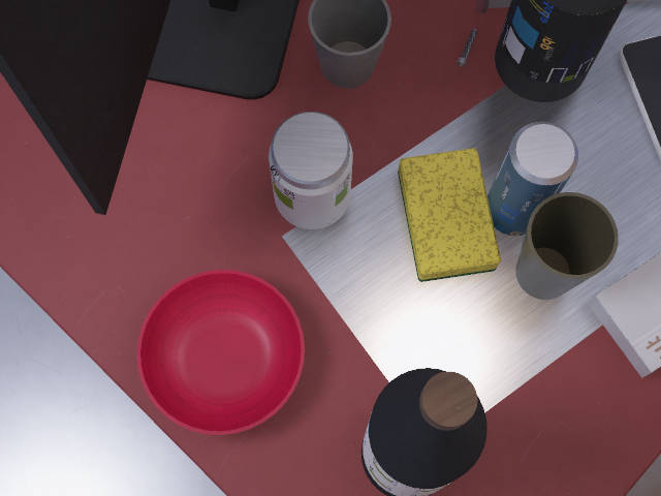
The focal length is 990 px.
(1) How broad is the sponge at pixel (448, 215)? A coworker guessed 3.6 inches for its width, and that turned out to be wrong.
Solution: 2.9 inches
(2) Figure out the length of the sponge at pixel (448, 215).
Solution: 4.4 inches
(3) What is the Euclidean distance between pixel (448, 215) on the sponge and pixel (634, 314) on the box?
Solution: 6.9 inches
